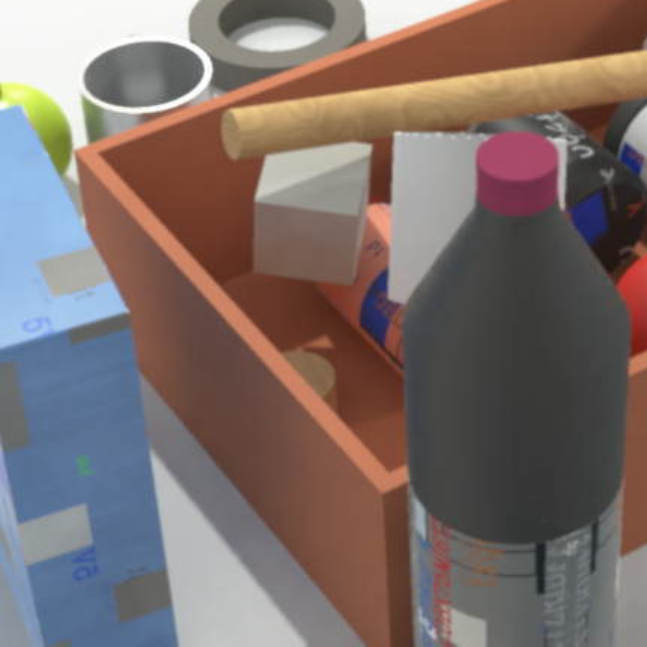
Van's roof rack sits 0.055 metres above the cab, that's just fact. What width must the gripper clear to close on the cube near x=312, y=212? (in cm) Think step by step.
Distance from the camera ≈ 107.2 cm
Edges: (254, 203), (366, 215)
Size in the image = √((366 - 254)² + (215 - 203)²) = 113 px
Focal length ≈ 2120 px
Actual size = distance from the camera × size in the image / focal length = 107.2 × 113 / 2120 = 5.7 cm
